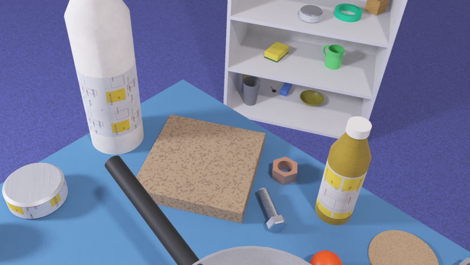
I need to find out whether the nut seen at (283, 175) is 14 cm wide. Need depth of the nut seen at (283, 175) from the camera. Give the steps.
Physical span ~ 3.9 cm
Edge pixels: (272, 169), (297, 172)
Span in pixels = sqrt((297 - 272)**2 + (172 - 169)**2) = 25 px
Focal length ~ 460 px
Distance = focal length * physical span / span in pixels = 460 * 3.9 / 25 = 71.8 cm
